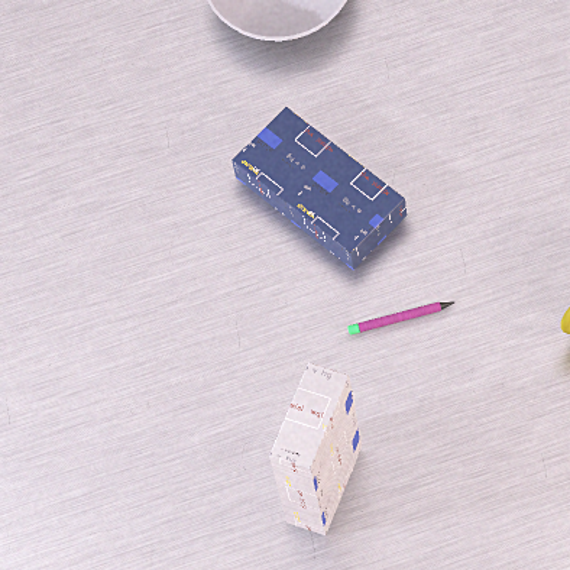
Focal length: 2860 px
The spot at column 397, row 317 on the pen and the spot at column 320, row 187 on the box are 15 cm apart.
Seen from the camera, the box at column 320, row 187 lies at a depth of 277 cm.
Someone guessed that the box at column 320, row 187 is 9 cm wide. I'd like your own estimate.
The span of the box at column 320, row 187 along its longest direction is 16 cm.
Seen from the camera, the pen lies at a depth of 275 cm.
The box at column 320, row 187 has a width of 8 cm.
